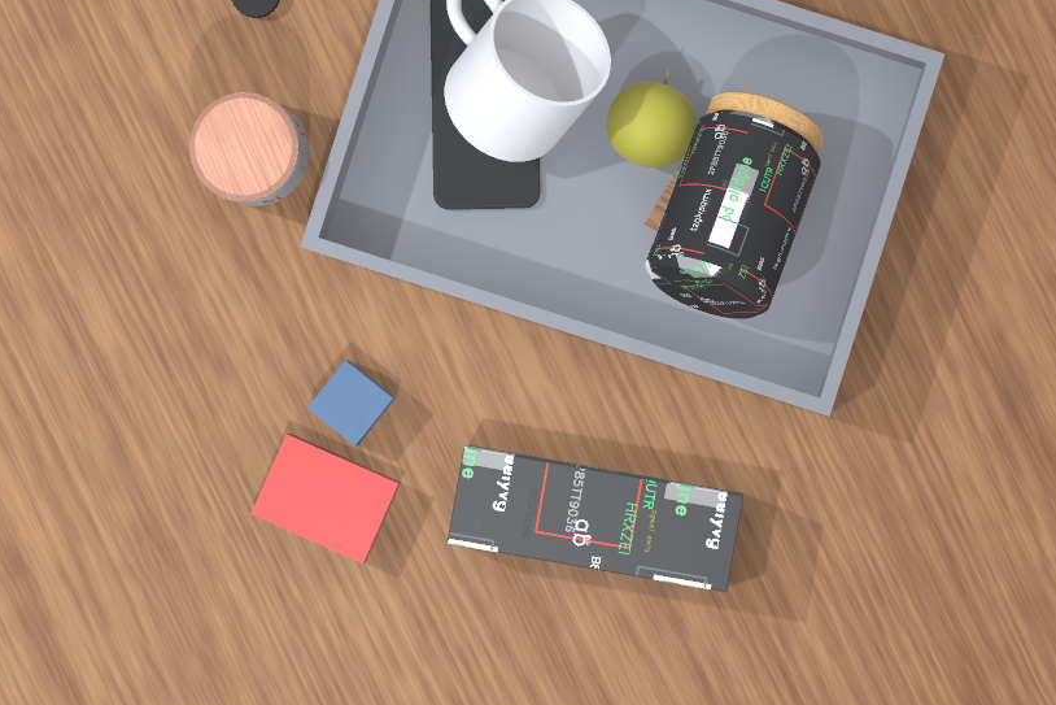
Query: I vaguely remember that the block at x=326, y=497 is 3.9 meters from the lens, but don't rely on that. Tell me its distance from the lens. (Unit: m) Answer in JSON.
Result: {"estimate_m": 3.55}
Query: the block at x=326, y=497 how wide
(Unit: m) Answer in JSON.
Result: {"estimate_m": 0.09}
